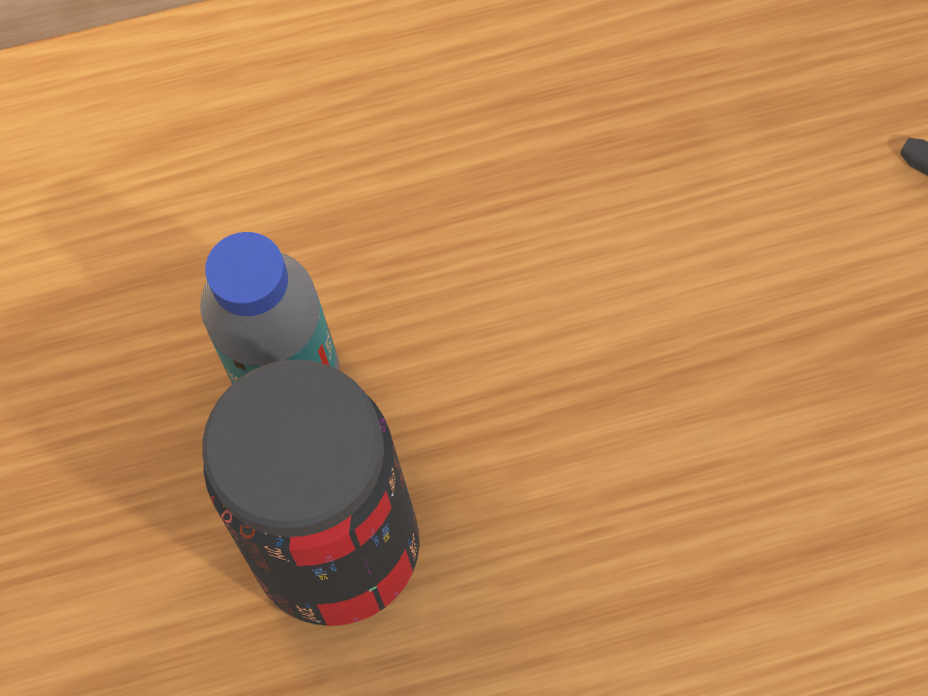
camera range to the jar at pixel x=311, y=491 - 31 inches
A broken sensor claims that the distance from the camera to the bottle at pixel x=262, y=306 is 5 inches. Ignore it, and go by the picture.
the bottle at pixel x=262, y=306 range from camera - 33 inches
